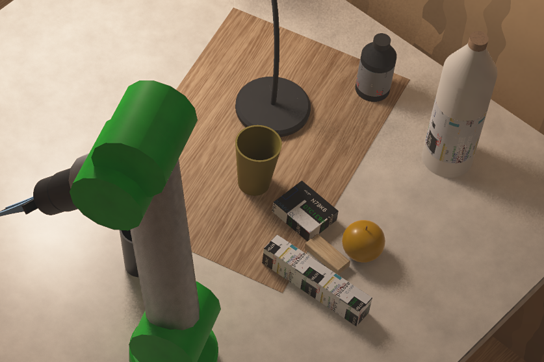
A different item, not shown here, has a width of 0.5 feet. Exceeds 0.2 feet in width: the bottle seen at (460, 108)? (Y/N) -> Y
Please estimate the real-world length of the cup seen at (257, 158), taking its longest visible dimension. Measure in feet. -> 0.4 feet
